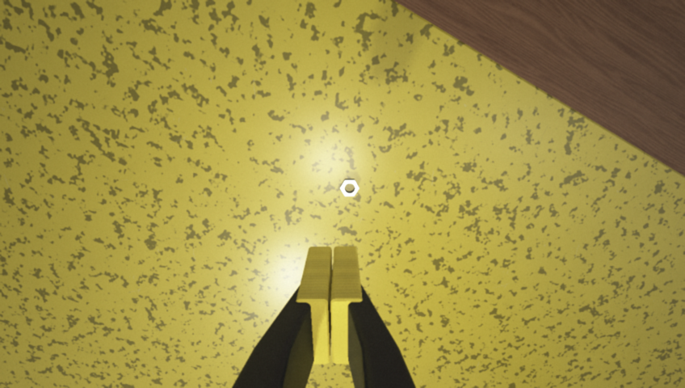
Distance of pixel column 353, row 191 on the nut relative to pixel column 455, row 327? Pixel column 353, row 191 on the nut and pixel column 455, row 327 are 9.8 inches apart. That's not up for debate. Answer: 9.8 inches
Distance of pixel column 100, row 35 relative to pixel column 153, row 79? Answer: 2.2 inches
